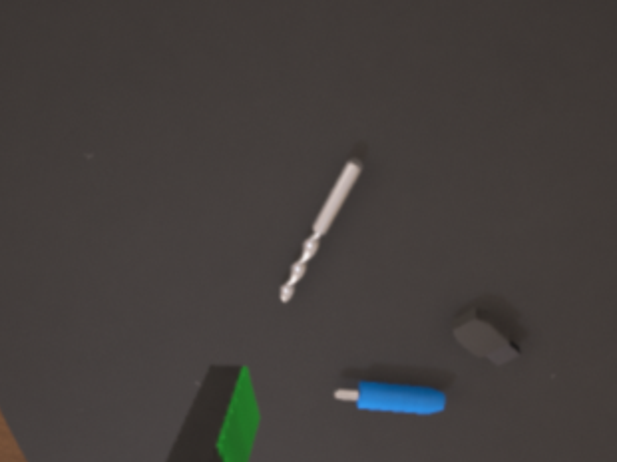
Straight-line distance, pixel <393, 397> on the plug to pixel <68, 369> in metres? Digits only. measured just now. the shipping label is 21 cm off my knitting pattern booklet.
0.164
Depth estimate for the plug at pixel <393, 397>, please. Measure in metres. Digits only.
0.253
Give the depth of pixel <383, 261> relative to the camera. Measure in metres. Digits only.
0.212
